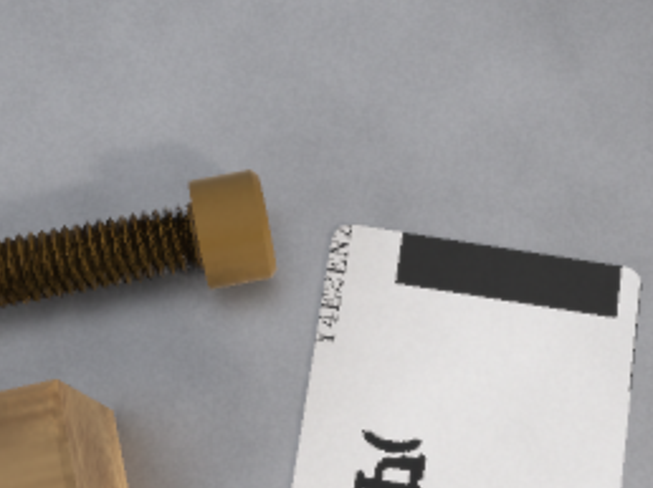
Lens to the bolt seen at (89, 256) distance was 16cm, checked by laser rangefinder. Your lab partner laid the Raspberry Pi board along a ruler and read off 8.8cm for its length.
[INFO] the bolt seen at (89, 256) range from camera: 16cm
